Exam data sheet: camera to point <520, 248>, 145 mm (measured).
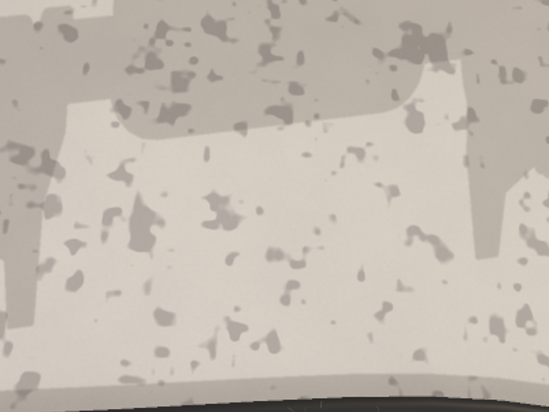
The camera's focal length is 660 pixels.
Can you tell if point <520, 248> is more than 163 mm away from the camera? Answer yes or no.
no
